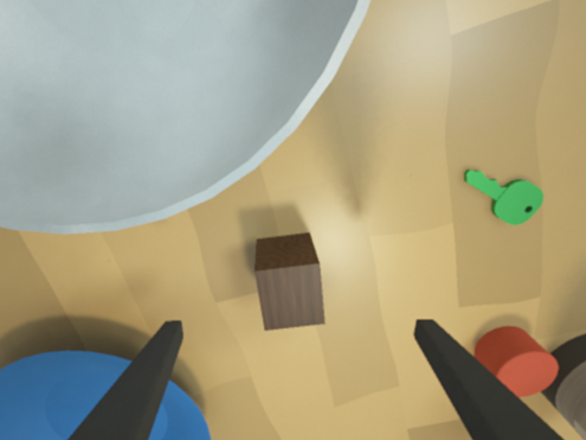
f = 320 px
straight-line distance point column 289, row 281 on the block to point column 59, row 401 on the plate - 18.7 cm
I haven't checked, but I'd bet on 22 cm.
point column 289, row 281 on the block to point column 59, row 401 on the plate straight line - 18.7 cm
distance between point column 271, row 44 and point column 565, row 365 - 25.2 cm
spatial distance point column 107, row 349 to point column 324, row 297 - 14.1 cm
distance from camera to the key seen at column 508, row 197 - 17.5 cm
